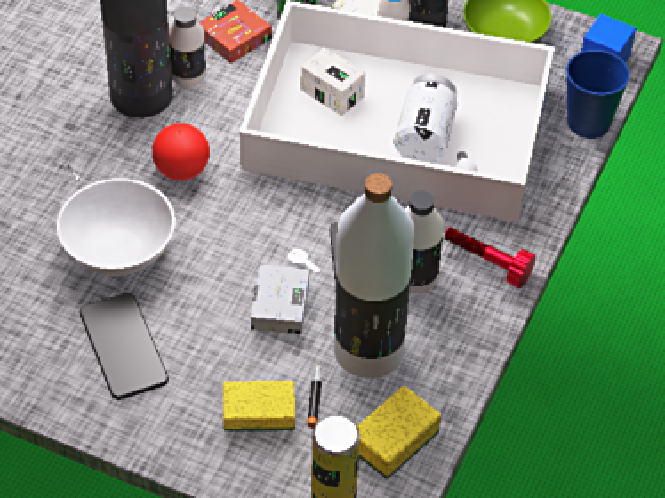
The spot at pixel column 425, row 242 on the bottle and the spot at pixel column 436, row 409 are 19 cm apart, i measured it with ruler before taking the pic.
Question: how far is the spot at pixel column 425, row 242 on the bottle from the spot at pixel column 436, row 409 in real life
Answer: Straight line: 19 cm.

